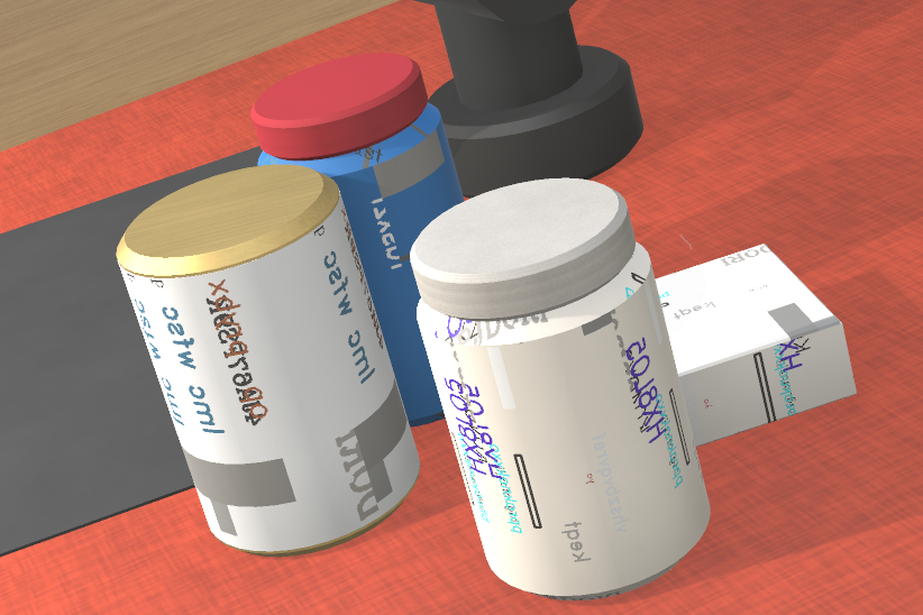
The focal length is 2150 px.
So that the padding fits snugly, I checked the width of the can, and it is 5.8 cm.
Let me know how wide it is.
5.8 cm
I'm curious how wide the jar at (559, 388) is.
5.4 cm wide.
